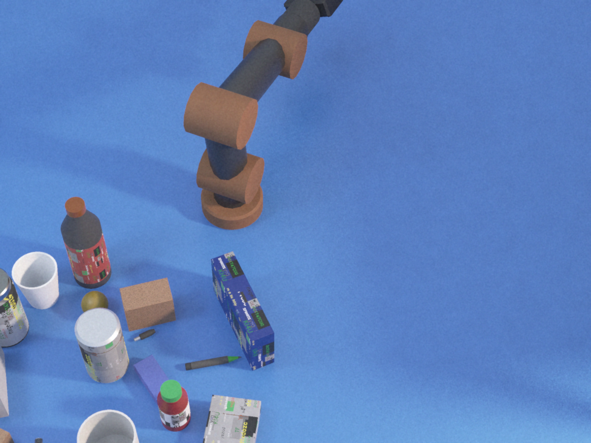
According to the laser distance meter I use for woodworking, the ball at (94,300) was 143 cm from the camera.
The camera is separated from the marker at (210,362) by 141 cm.
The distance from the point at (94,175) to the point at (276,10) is 48 cm.
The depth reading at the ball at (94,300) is 143 cm.
